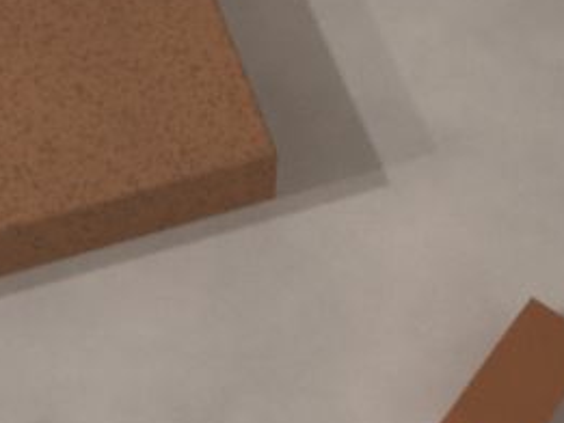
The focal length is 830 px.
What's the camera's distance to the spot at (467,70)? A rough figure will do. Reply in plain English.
I'd estimate 29 cm.
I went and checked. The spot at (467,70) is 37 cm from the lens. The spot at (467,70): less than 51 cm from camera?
Yes.
